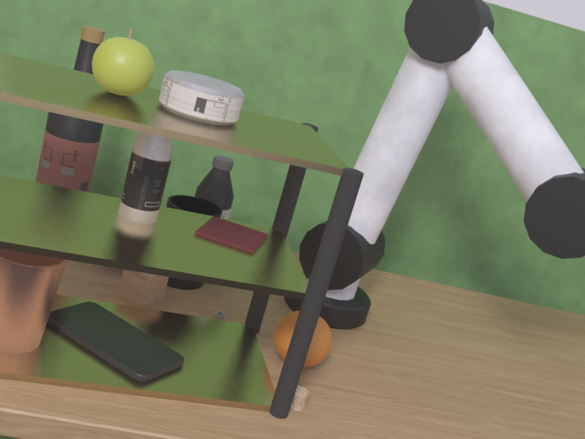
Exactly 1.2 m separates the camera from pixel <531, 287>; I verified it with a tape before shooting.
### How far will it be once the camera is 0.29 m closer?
0.91 m.

